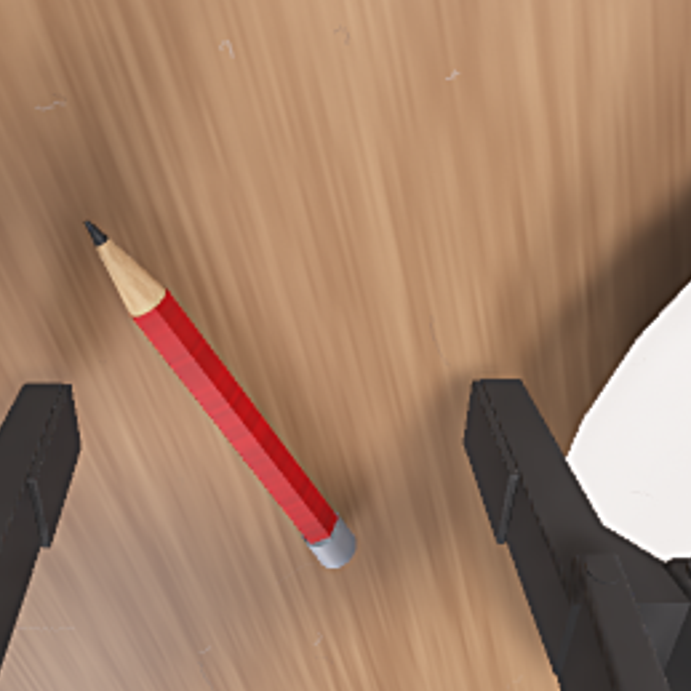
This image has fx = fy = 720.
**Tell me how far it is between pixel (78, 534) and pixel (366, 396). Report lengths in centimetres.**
8.3

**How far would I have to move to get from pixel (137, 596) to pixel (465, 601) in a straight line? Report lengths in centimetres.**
8.7

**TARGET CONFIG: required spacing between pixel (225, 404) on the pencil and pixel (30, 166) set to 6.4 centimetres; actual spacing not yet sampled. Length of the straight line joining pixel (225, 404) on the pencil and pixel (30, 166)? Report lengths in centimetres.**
6.2

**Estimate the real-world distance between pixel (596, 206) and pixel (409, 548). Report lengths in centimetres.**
10

